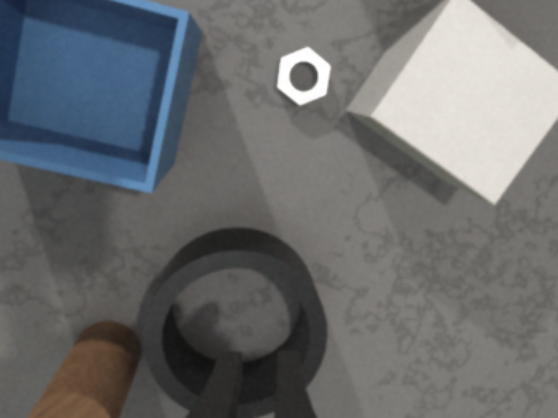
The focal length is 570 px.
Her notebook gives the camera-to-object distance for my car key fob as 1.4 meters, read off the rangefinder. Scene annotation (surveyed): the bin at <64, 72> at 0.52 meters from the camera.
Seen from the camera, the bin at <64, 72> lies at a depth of 0.52 meters.
